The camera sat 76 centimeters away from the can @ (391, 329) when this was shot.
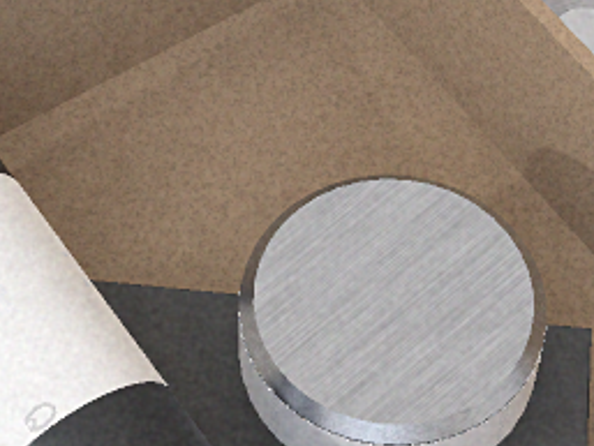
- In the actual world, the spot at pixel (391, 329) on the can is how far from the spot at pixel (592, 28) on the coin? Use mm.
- 226 mm.
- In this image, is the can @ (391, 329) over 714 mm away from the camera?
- Yes.
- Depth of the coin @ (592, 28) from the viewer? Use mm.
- 934 mm.
